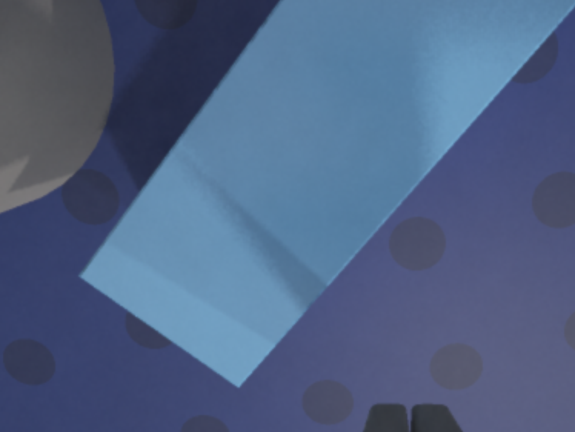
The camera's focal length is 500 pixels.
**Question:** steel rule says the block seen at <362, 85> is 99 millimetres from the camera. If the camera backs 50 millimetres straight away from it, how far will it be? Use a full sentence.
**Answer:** That would be 149 millimetres.

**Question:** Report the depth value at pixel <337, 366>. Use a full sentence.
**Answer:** The distance between the lens and pixel <337, 366> is 165 millimetres.

